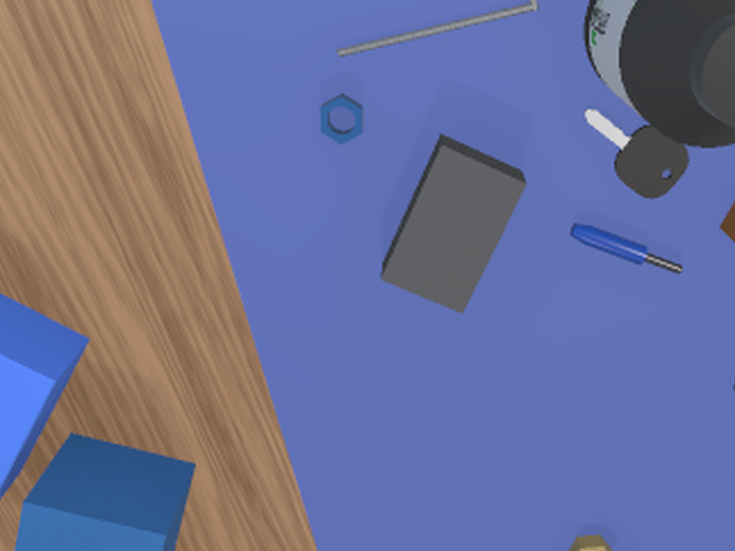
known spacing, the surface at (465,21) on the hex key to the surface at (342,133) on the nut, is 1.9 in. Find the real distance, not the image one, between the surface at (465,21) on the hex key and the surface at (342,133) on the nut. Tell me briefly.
1.9 in

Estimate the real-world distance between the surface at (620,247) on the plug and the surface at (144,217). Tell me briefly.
It comes to 5.8 in.

